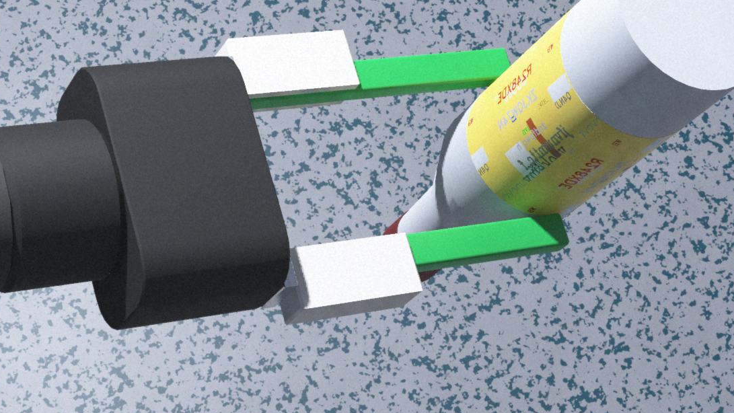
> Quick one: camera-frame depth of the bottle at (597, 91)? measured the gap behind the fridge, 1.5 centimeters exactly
Approx. 65.7 centimeters.
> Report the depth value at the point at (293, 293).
Approx. 66.6 centimeters.
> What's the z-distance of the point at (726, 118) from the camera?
Approx. 216.1 centimeters.
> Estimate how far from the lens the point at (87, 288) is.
Approx. 202.7 centimeters.
